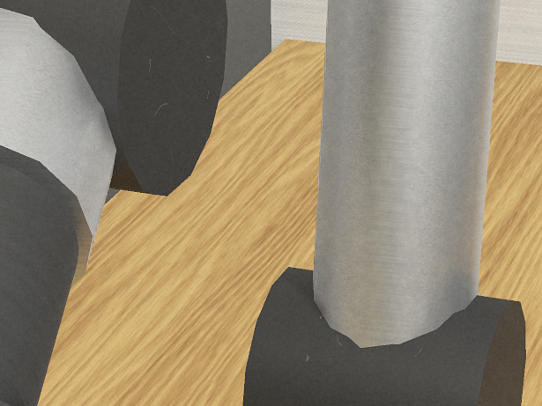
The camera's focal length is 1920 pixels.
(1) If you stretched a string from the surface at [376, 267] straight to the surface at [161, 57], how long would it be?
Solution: ~13.5 centimeters.
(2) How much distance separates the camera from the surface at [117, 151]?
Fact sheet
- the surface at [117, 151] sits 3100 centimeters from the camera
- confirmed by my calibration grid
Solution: I think there's been a mix-up: it looks like 44.1 centimeters, not 3100 centimeters.
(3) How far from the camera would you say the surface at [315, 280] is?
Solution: ~58.3 centimeters.
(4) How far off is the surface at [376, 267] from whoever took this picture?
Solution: ~56.4 centimeters.
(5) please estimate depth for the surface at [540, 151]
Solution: ~128.8 centimeters.
